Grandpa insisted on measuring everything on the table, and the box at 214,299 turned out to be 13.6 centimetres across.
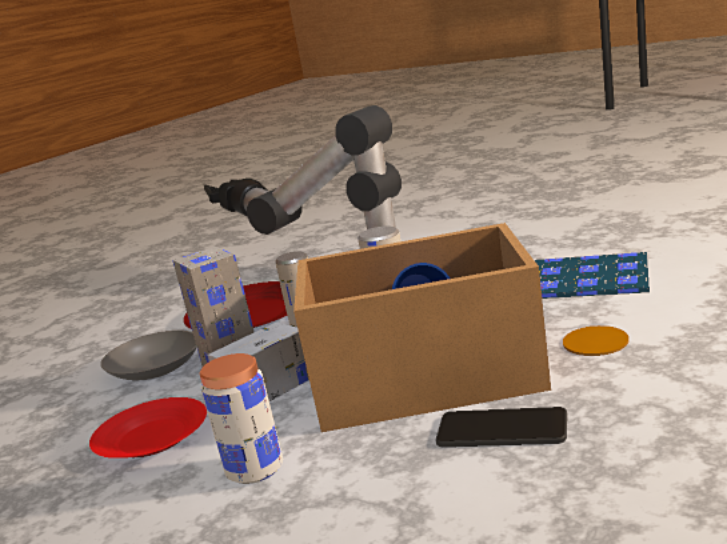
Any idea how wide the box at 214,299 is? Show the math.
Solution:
Physical size ≈ 13.6 cm (as stated)
So the width is 13.6 cm.
